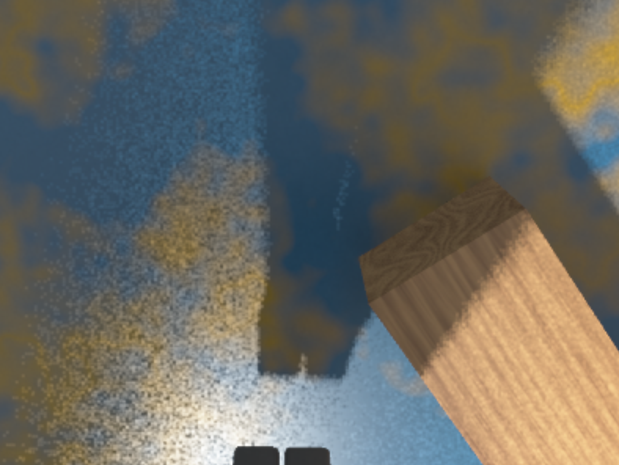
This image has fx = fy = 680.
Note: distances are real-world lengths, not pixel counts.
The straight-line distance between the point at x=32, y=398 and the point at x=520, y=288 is 10.9 centimetres.
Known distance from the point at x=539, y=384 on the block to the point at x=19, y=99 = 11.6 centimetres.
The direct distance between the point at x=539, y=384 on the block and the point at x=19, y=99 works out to 11.6 centimetres.
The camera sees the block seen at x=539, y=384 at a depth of 13 centimetres.
